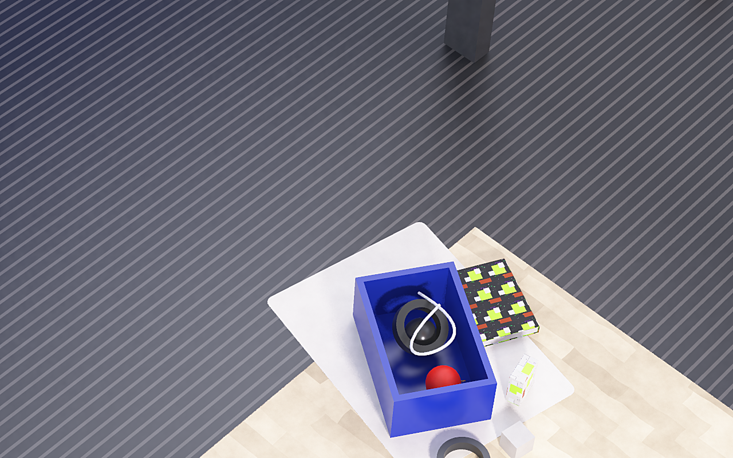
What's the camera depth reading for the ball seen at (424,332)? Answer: ~356 centimeters
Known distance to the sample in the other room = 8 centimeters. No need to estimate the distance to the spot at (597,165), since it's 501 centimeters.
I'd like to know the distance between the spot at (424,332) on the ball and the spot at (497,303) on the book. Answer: ~19 centimeters
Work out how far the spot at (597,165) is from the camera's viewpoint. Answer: 501 centimeters
